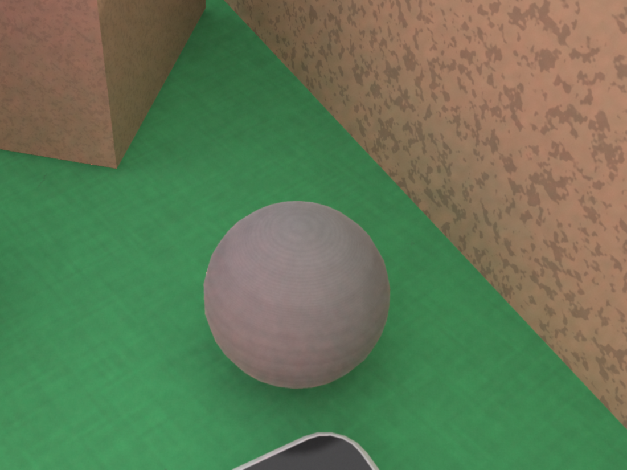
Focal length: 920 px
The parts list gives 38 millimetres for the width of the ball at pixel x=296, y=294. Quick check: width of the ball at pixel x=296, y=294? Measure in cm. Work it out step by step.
True size = 3.8 cm (from the question)
No estimate is needed, so the answer is 3.8 cm.
